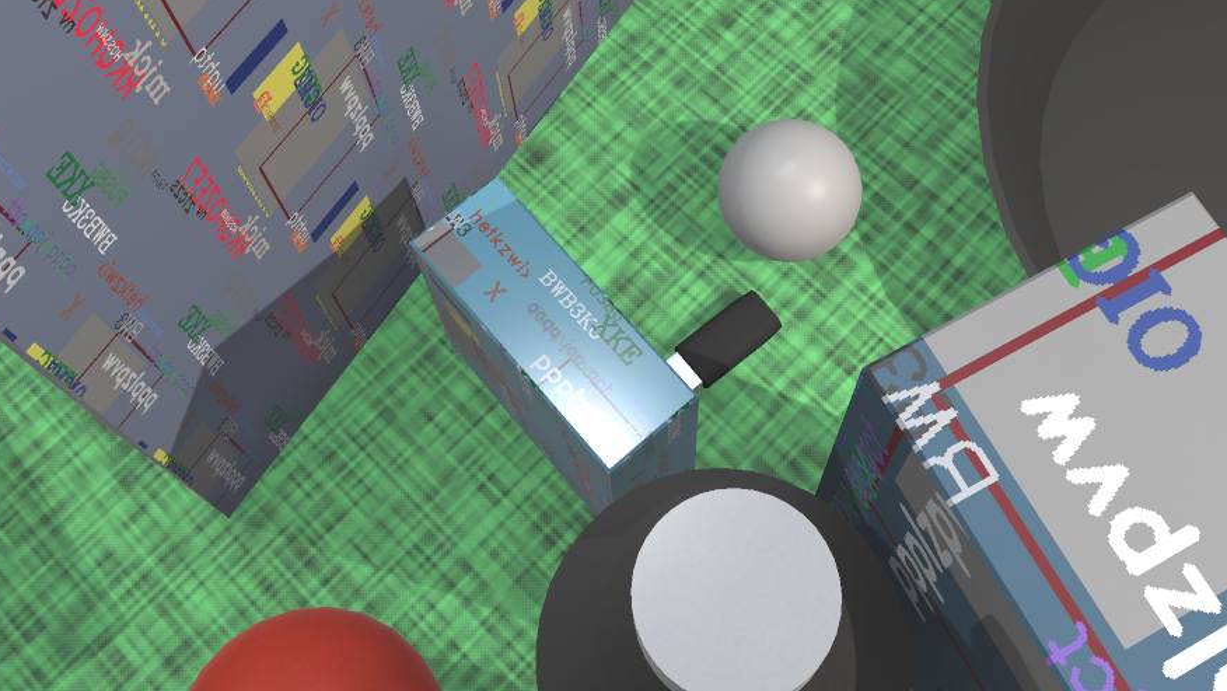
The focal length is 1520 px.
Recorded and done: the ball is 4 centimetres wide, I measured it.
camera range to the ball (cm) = 41.3
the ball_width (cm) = 4
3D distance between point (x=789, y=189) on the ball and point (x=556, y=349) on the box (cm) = 9.3
